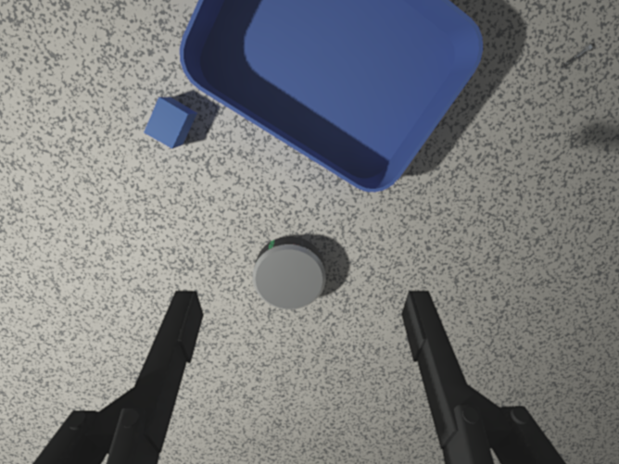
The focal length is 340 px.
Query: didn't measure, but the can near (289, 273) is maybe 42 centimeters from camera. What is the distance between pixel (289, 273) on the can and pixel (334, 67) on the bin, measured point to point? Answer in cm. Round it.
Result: 22
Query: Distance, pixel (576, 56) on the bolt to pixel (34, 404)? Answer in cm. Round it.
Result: 80
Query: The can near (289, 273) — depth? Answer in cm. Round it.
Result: 39
